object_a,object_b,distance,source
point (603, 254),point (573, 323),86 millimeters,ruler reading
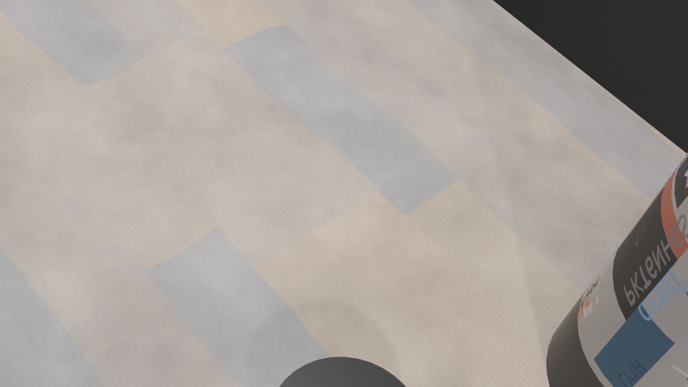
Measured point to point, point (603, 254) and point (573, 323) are 86 millimeters apart.
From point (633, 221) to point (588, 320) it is 130 millimeters.
